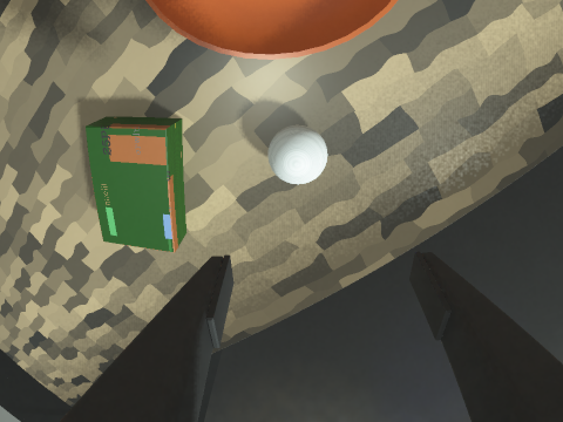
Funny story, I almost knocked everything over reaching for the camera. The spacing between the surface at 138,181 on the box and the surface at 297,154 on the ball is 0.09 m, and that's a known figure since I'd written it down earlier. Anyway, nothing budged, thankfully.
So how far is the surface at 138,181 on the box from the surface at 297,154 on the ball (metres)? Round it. 0.09
